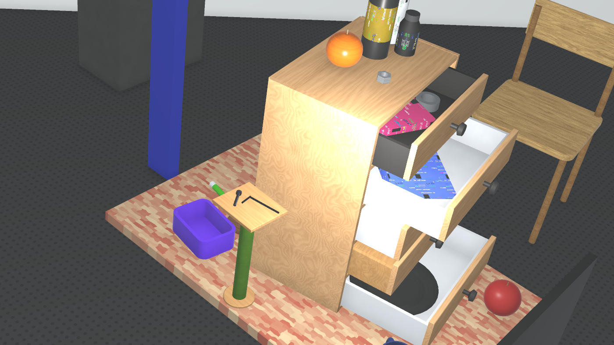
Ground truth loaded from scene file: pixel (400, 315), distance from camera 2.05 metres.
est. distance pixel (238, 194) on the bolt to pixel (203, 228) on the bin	0.39 metres
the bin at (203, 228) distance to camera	2.32 metres
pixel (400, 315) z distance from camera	2.05 metres
